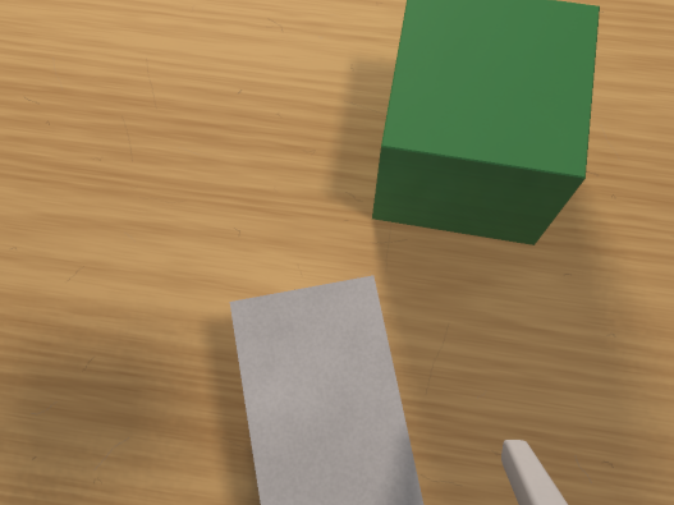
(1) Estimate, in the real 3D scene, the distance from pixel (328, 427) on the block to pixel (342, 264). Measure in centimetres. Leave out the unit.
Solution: 6.8
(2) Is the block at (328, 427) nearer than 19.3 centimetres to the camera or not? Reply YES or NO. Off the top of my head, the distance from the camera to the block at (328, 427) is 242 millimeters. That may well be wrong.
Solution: YES
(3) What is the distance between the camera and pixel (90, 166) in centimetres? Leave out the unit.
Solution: 22.7
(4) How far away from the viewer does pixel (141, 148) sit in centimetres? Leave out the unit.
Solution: 22.8
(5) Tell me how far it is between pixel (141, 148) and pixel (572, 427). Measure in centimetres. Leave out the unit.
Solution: 14.8
